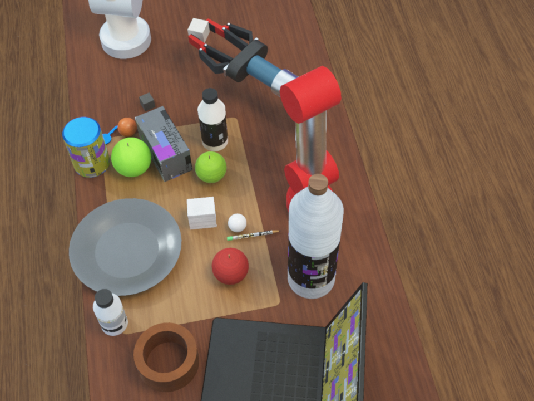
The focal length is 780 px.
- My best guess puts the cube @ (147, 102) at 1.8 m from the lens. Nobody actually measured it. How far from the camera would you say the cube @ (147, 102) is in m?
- 1.66 meters
